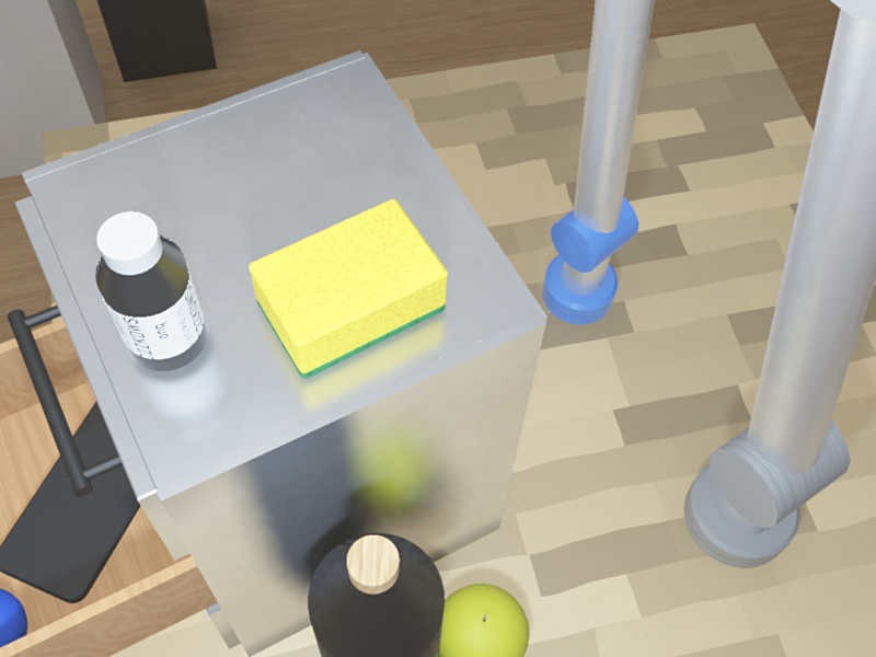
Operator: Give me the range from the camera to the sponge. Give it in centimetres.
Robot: 58.2 centimeters
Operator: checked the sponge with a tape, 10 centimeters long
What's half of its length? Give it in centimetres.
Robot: 5 centimeters
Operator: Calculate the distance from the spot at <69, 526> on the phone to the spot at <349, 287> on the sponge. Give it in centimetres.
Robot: 34.3 centimeters
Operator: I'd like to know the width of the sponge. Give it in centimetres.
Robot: 7 centimeters
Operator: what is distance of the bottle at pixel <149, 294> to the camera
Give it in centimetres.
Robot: 52.6 centimeters
